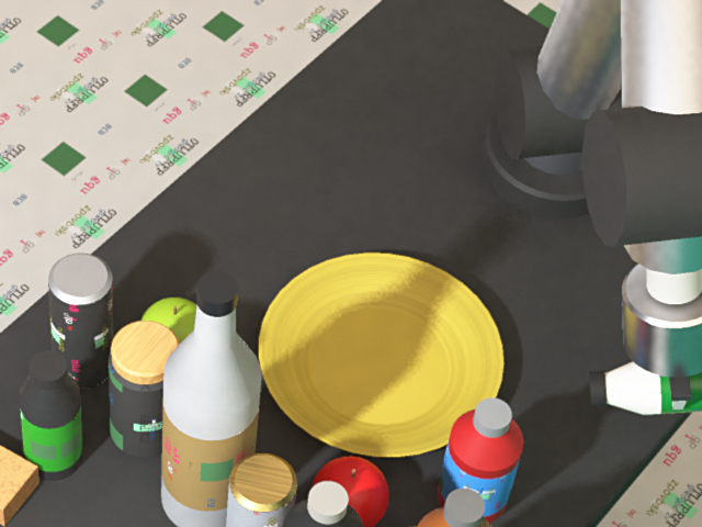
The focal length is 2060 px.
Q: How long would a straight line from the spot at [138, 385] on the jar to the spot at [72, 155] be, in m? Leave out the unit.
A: 1.37
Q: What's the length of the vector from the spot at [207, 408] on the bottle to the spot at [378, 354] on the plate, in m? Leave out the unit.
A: 0.3
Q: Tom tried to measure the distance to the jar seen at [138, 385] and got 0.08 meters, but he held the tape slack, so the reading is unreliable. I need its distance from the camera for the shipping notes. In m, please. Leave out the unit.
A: 1.68
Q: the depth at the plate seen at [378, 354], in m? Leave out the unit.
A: 1.85
